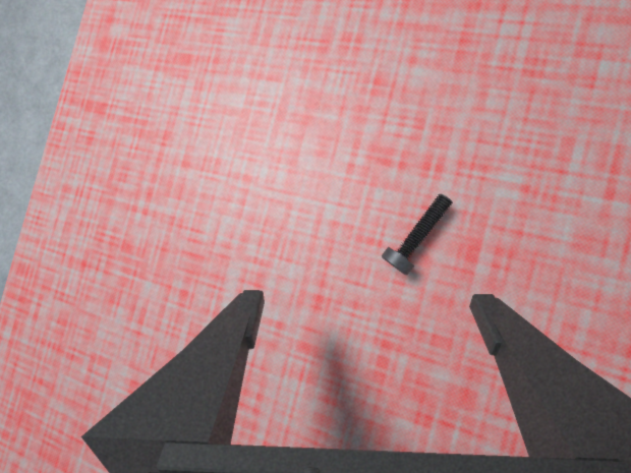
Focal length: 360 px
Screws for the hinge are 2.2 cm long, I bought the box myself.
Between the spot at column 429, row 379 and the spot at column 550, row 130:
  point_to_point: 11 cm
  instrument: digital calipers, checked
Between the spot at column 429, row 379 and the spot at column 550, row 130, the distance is 11 cm.
